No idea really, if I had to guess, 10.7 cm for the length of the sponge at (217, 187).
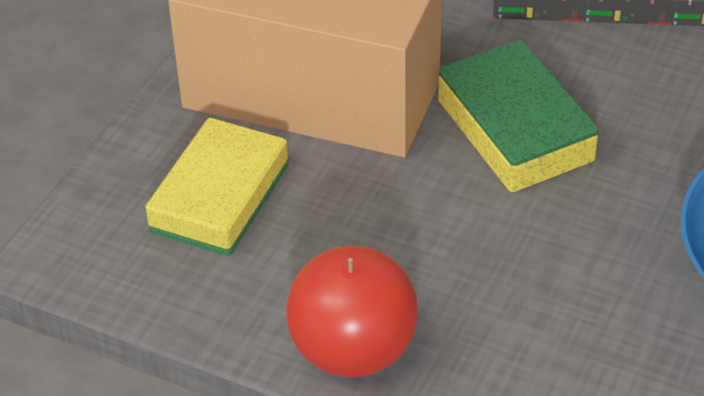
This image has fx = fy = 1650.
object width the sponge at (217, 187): 6.4 cm
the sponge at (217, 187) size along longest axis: 9.2 cm
